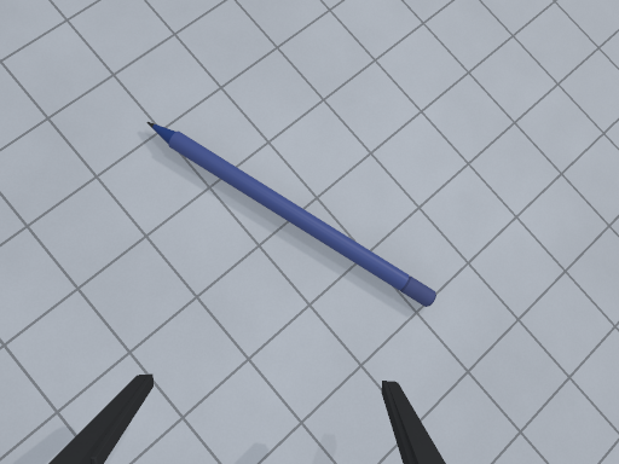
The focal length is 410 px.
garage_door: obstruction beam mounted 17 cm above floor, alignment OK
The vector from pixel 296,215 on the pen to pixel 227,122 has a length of 5 cm.
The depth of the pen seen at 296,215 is 17 cm.
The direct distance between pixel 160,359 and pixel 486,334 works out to 14 cm.
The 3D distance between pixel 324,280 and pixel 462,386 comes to 7 cm.
